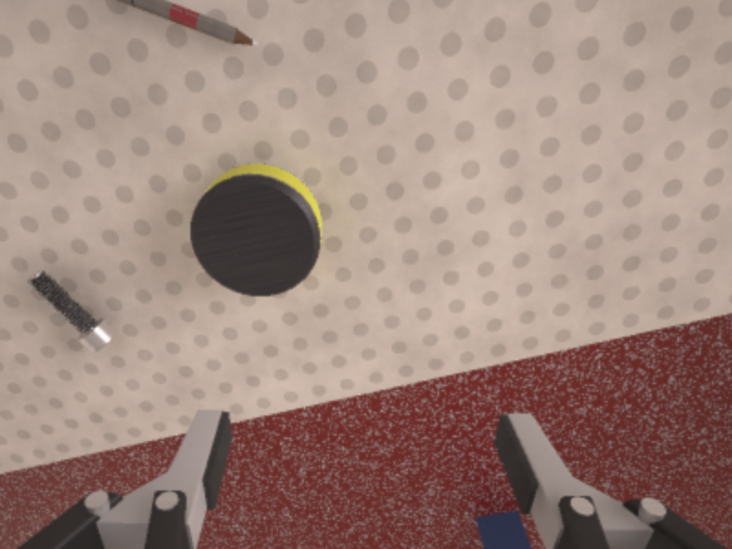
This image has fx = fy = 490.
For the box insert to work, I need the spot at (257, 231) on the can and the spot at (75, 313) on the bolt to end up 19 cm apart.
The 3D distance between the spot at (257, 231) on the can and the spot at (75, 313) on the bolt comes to 16 cm.
